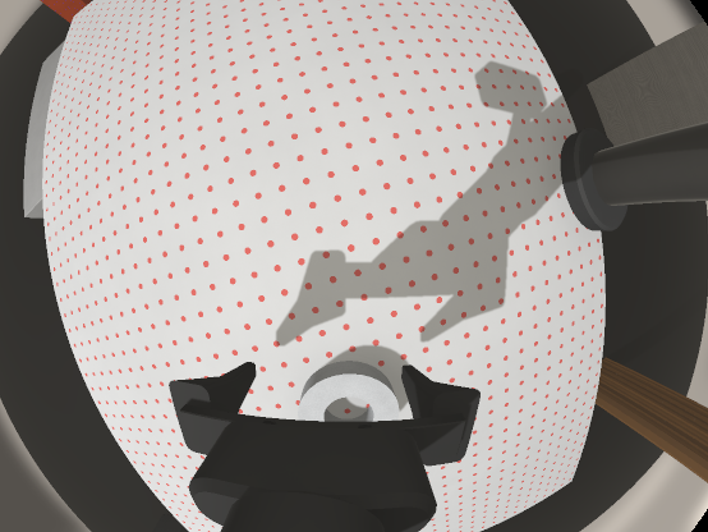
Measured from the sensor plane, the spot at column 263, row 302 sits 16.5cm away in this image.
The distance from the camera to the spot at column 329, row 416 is 16.9cm.
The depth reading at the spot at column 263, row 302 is 16.5cm.
